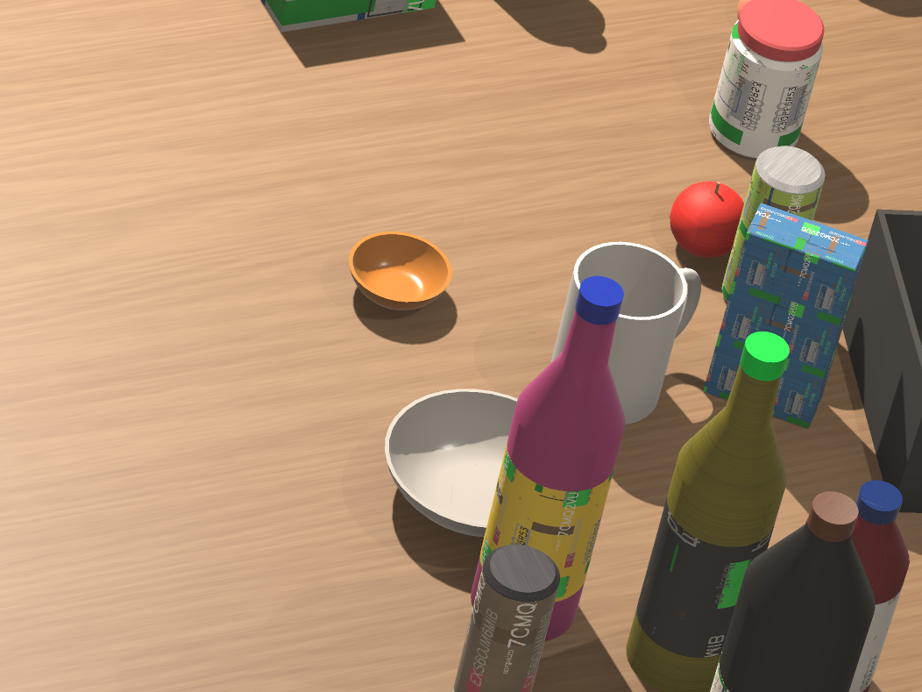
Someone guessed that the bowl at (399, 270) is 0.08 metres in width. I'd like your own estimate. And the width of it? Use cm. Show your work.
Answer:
Depth ≈ 370.0 cm
Endpoints: (351, 271), (450, 271)
Span in pixels = 450 − 351 = 99 px
Focal length ≈ 4920 px
Real span = depth × span in pixels ÷ focal length = 370.0 × 99 ÷ 4920 = 7.4 cm
